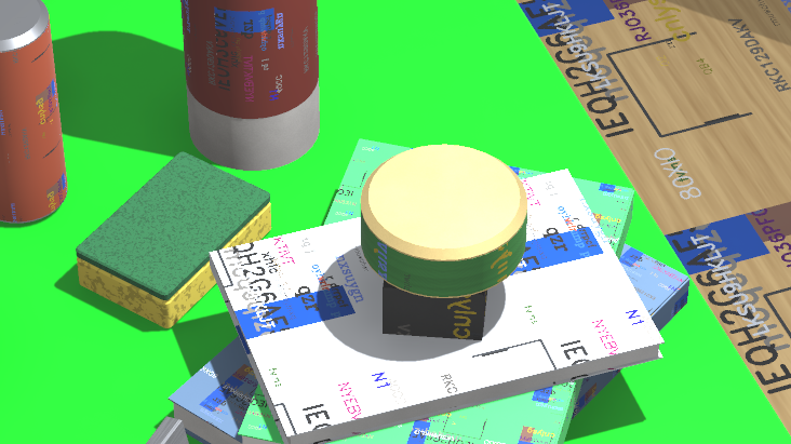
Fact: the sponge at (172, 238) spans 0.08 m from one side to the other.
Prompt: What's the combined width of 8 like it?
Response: 0.64 m

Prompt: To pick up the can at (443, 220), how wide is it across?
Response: about 0.1 m

